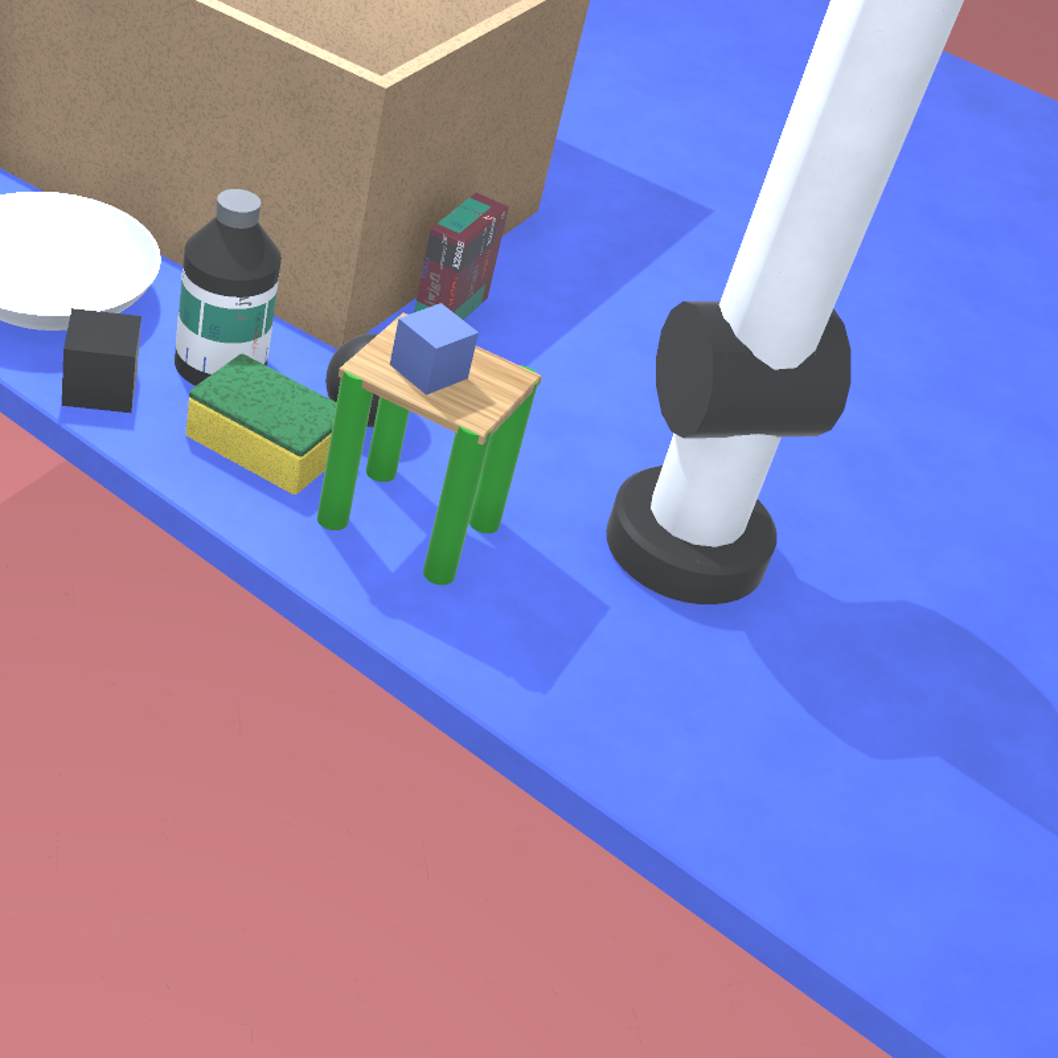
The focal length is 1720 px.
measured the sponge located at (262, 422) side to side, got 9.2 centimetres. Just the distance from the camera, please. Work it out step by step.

Actual size ≈ 9.2 cm, as given
Edge pixels: (239, 464), (285, 376)
Size in pixels = √((285 − 239)² + (464 − 376)²) = 99 px
Distance = focal length × actual size / size in pixels = 1720 × 9.2 / 99 = 159.8 cm
